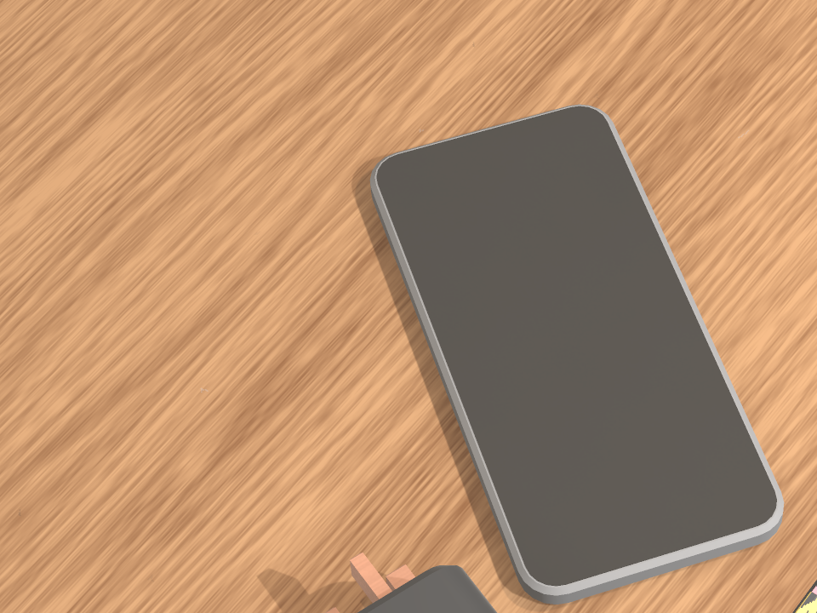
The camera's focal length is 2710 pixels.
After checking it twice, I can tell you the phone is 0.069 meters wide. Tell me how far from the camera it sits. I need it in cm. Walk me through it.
Real span = 6.9 cm, as given
Edge pixels: (449, 397), (694, 303)
Span in pixels = sqrt((694 - 449)**2 + (397 - 303)**2) = 262 px
Depth = focal length * real span / span in pixels = 2710 * 6.9 / 262 = 71.4 cm
